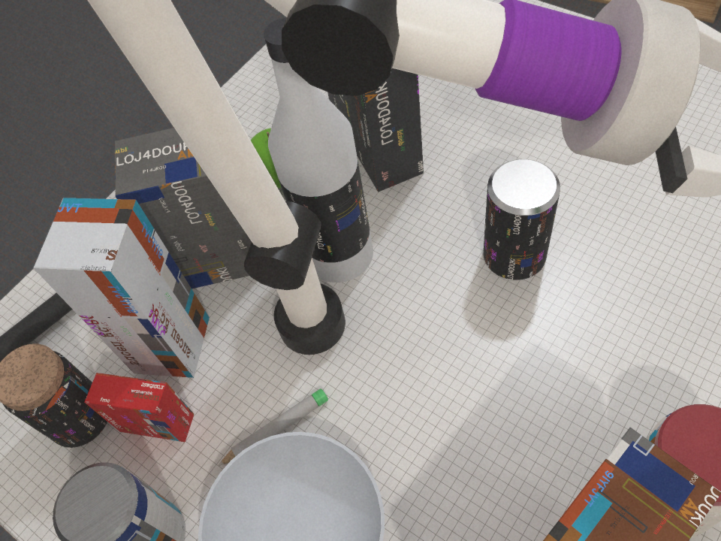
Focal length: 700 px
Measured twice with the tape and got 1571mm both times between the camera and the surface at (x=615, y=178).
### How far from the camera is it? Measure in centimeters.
157.1 centimeters

